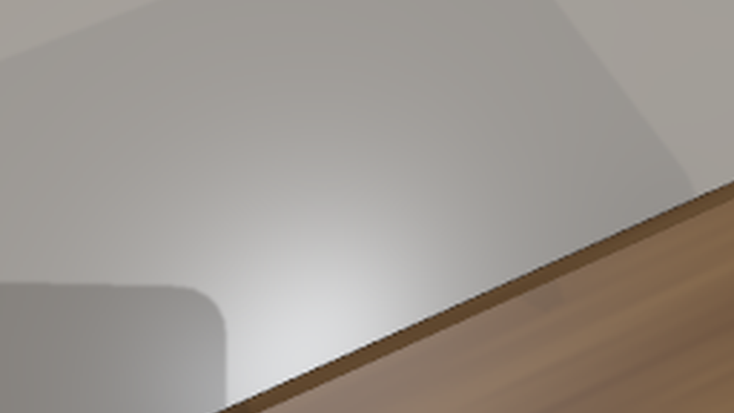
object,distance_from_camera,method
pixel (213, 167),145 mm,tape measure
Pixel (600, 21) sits 152 mm from the camera.
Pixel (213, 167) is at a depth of 145 mm.
